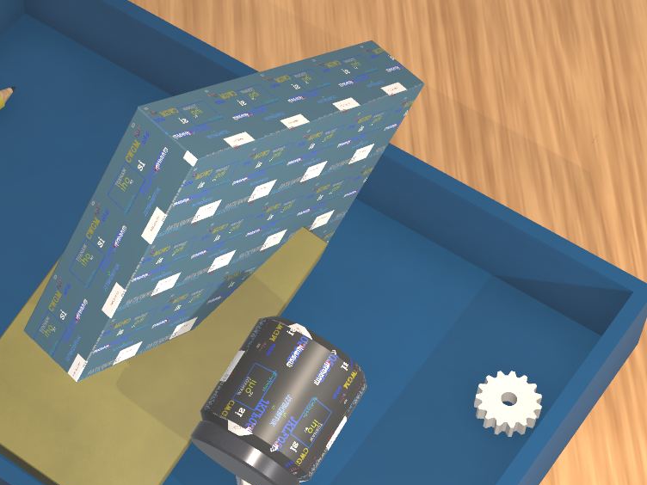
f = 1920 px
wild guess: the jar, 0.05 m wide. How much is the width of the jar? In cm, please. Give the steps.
Depth ≈ 129.8 cm
Opposite edges: (225, 372), (333, 441)
Size in the image = √((333 − 225)² + (441 − 372)²) = 128 px
Actual size = depth × size in the image ÷ focal length = 129.8 × 128 ÷ 1920 = 8.7 cm
